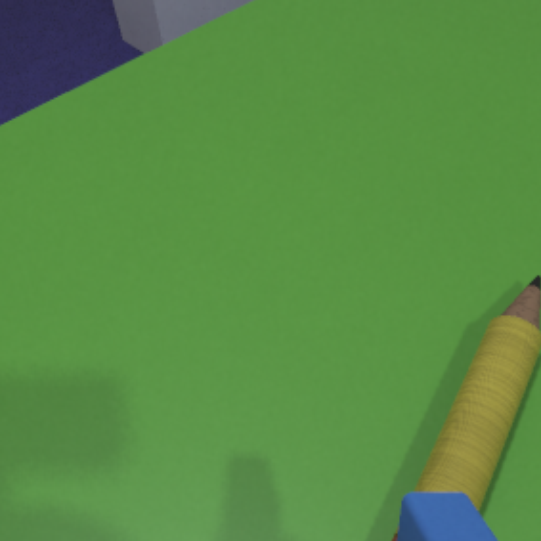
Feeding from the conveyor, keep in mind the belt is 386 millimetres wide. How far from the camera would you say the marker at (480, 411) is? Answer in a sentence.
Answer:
The camera is 217 millimetres from the marker at (480, 411).
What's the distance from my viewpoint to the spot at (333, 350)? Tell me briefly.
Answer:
About 257 millimetres.
